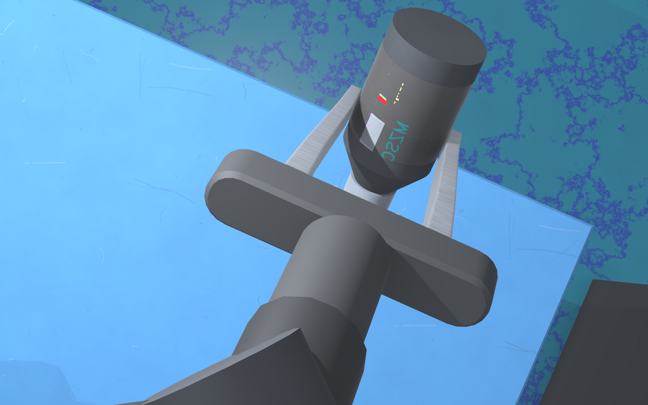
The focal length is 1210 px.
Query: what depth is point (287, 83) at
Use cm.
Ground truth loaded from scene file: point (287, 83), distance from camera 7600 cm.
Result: It looks closer to 172.9 cm, so I'd double-check that 7600 cm.
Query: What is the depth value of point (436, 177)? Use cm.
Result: Approx. 67.4 cm.
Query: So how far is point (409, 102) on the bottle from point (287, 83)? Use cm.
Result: Approx. 106.9 cm.
